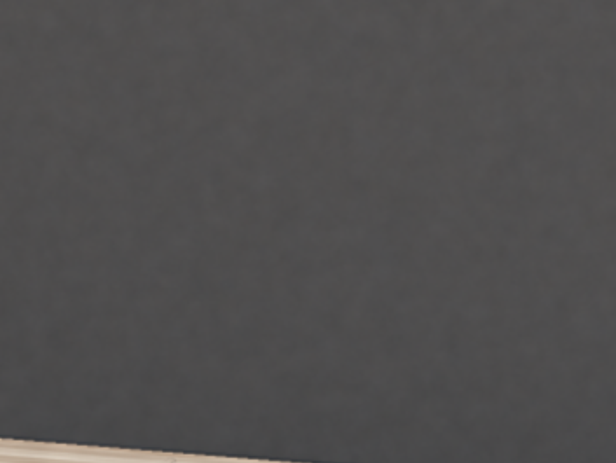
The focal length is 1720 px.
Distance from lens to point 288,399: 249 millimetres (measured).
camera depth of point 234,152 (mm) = 242
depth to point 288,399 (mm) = 249
